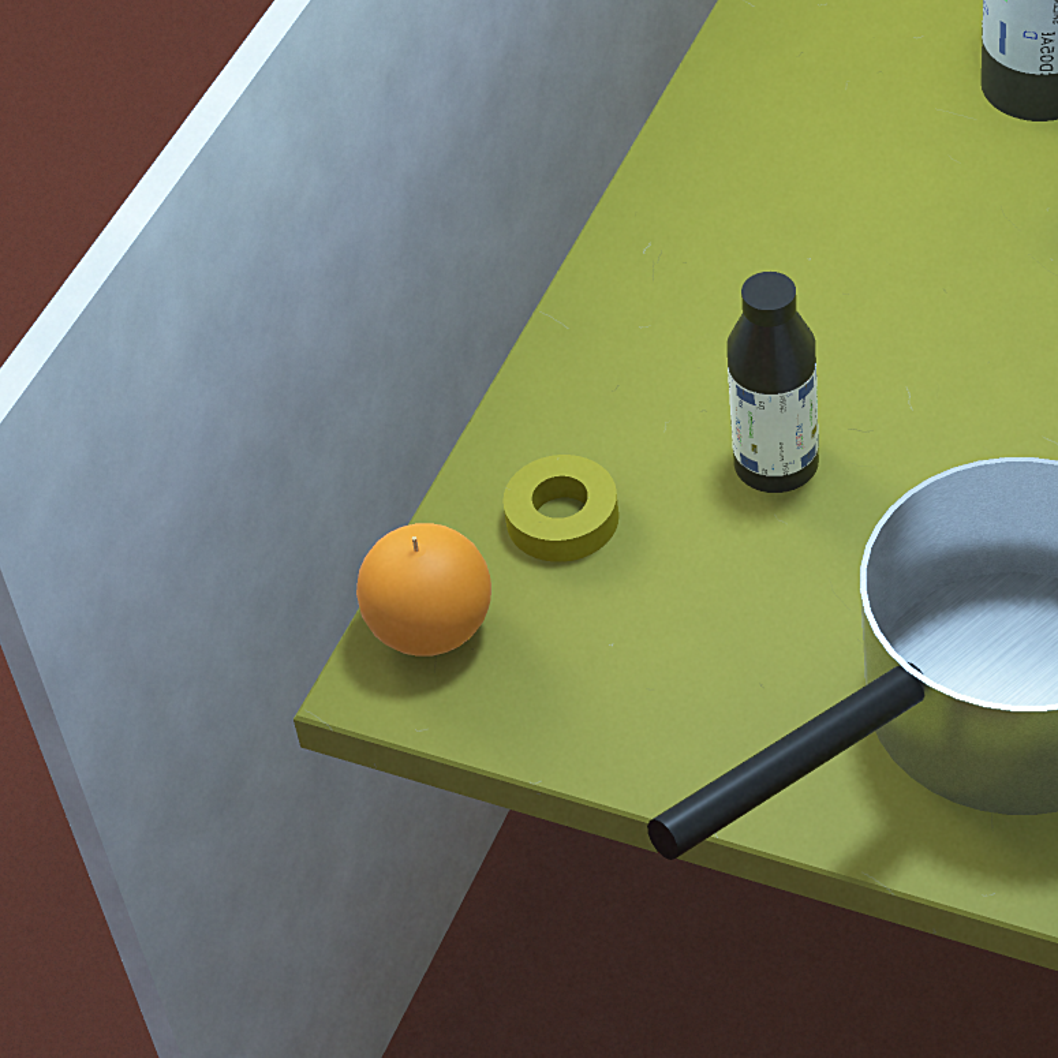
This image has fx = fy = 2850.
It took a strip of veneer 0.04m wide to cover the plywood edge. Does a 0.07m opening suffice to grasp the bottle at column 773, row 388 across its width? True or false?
true
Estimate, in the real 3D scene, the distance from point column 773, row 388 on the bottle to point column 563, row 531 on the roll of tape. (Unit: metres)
0.15m
